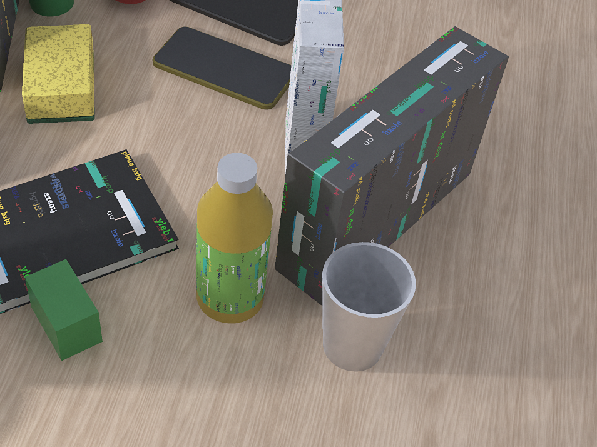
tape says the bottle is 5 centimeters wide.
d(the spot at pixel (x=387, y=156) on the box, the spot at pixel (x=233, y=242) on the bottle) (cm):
12
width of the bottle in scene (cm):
5
